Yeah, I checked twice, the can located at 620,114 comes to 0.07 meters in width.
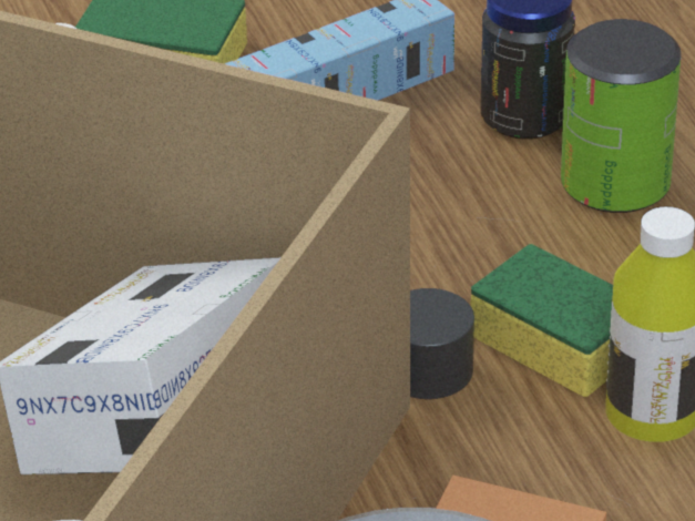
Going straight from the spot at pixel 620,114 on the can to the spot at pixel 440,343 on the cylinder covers 0.21 meters.
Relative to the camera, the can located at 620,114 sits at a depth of 1.61 meters.
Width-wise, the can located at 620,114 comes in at 0.07 meters.
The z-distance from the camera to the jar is 1.68 meters.
